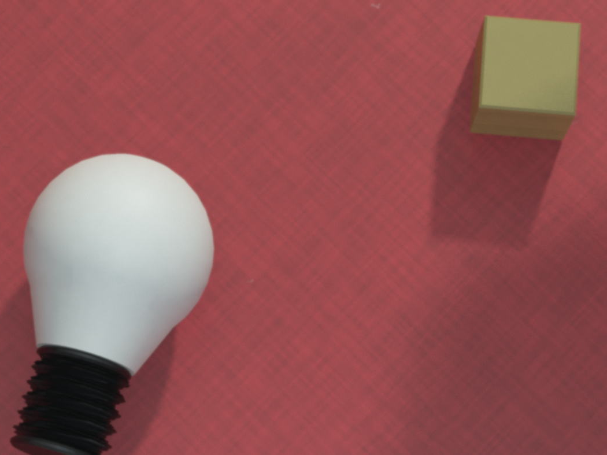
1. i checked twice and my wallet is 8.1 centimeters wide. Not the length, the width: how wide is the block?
approx. 2.8 centimeters
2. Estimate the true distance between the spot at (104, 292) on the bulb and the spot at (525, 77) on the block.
approx. 12.6 centimeters
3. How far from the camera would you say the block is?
approx. 65.7 centimeters
